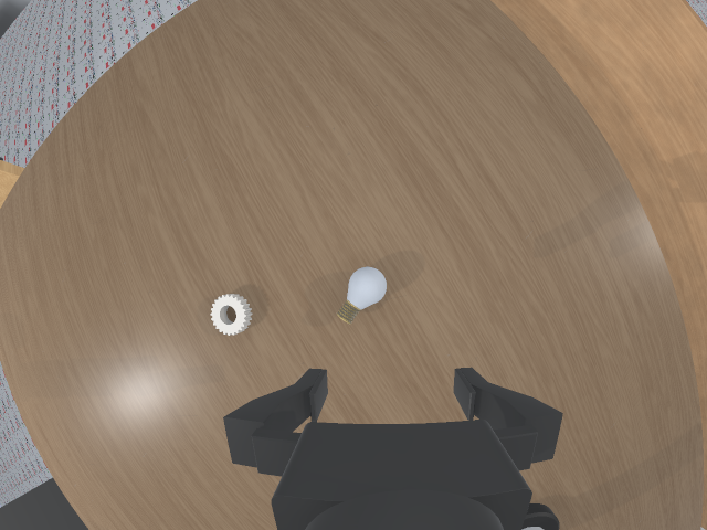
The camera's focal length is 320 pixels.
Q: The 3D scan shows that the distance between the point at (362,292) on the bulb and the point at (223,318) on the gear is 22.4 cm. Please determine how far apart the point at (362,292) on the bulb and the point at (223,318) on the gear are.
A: 22.4 cm
